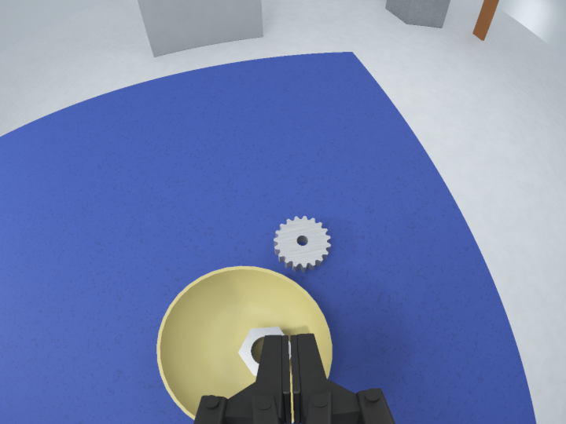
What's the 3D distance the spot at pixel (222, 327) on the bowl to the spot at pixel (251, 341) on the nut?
Between the spot at pixel (222, 327) on the bowl and the spot at pixel (251, 341) on the nut, the distance is 1.5 inches.
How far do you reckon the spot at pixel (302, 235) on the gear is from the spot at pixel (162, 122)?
Measured in 3D, the distance from the spot at pixel (302, 235) on the gear to the spot at pixel (162, 122) is 10.7 inches.
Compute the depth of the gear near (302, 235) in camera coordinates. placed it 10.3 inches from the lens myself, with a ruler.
Relative to the camera, the gear near (302, 235) sits at a depth of 10.3 inches.
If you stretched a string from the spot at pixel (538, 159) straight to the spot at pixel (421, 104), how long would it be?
Between the spot at pixel (538, 159) and the spot at pixel (421, 104), the distance is 28.9 inches.
